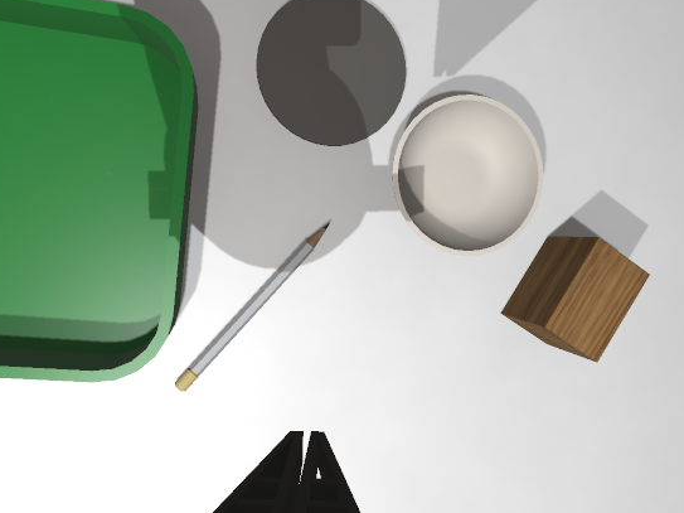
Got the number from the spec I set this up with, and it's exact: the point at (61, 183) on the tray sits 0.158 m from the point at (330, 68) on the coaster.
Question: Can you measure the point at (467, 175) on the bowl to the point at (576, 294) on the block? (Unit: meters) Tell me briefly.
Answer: Straight line: 0.093 m.

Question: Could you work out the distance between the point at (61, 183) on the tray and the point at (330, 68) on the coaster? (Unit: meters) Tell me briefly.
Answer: Straight line: 0.158 m.

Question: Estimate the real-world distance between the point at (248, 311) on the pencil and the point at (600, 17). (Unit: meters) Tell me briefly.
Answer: Straight line: 0.281 m.

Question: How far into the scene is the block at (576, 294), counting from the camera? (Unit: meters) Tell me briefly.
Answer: That's 0.312 m.

